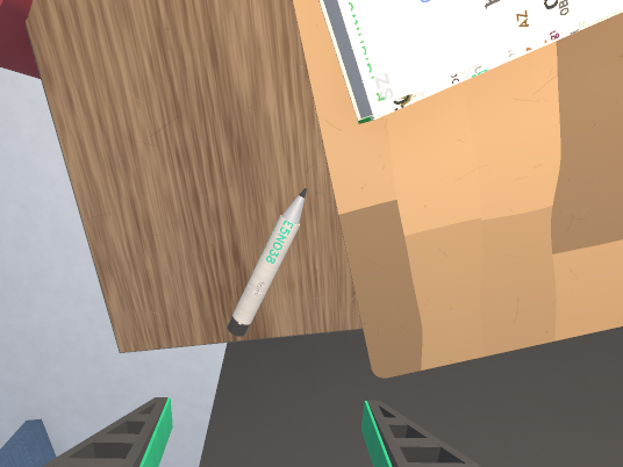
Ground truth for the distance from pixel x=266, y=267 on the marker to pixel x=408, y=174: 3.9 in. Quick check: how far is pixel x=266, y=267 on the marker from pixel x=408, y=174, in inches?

3.9 in

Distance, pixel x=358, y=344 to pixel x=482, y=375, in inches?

7.6 in

